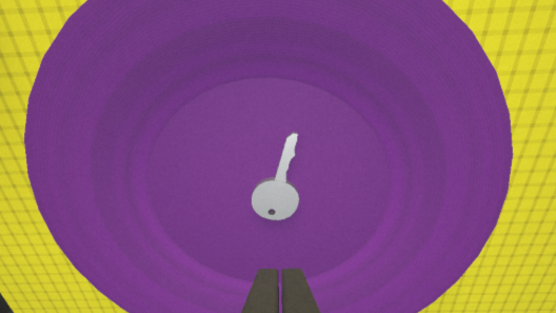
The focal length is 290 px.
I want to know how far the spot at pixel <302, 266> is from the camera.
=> 0.173 m
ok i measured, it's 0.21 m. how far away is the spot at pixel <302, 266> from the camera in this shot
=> 0.21 m
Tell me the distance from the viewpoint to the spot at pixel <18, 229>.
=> 0.205 m
